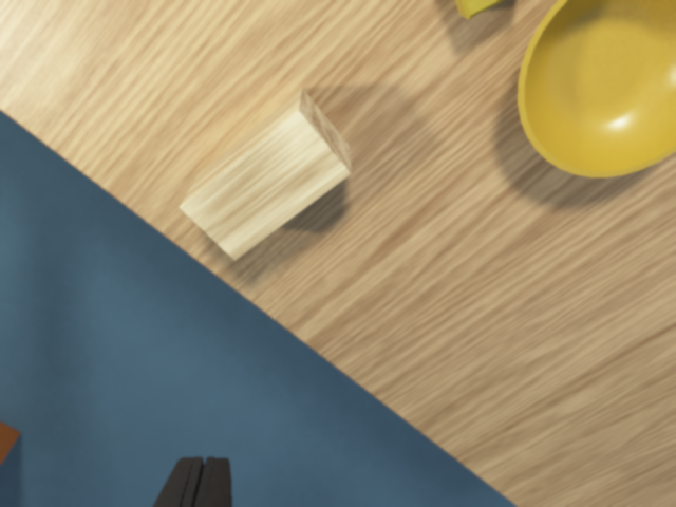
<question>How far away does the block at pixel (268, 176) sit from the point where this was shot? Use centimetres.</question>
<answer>25 centimetres</answer>
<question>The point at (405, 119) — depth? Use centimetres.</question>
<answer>28 centimetres</answer>
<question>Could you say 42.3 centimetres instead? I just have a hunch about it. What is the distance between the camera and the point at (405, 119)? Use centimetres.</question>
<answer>28 centimetres</answer>
